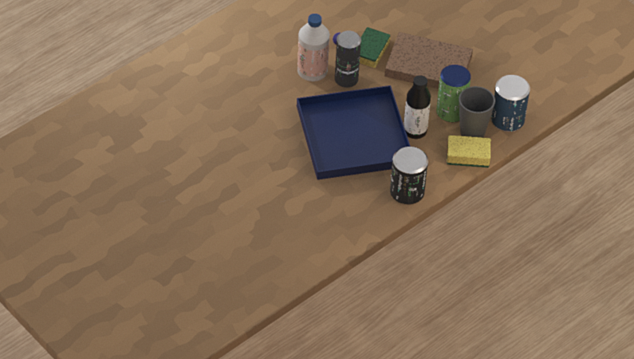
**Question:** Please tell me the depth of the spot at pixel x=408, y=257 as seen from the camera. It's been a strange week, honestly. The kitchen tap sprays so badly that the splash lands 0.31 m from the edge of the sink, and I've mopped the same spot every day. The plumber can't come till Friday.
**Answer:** 5.21 m

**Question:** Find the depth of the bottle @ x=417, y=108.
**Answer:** 4.45 m

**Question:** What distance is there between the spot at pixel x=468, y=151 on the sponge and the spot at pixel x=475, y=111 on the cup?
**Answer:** 0.12 m

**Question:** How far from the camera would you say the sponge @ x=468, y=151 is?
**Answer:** 4.46 m

